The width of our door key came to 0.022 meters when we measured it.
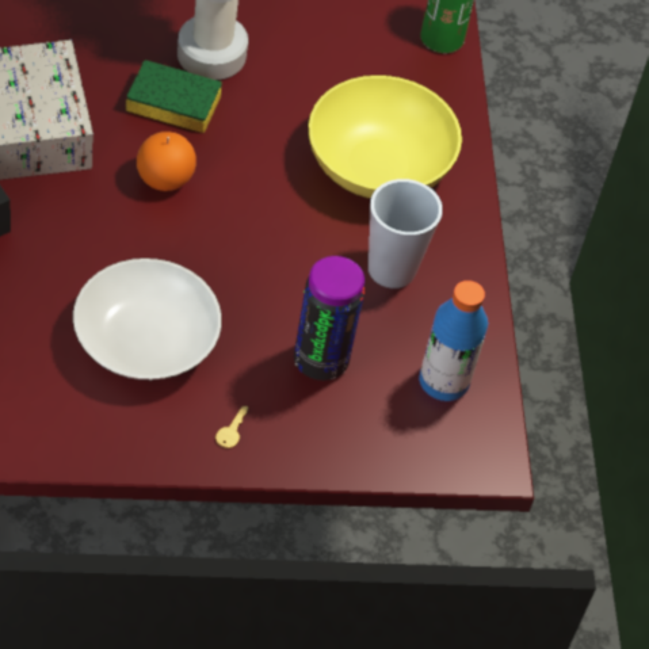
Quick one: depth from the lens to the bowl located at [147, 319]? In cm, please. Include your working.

Physical size ≈ 15.7 cm
Edge pixels: (73, 319), (220, 319)
Size in pixels = 220 - 73 = 147 px
Focal length ≈ 2030 px
Distance = focal length × physical size / size in pixels = 2030 × 15.7 / 147 = 216.8 cm
